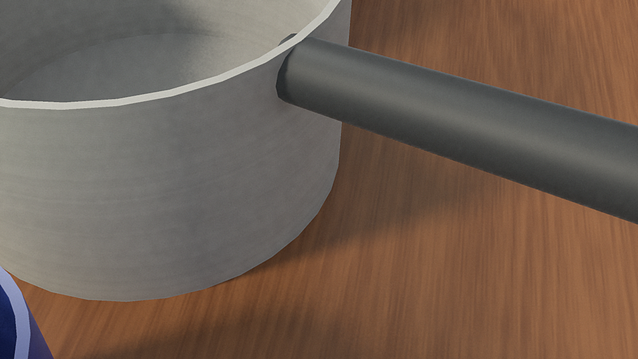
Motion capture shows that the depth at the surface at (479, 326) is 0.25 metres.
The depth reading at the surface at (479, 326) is 0.25 metres.
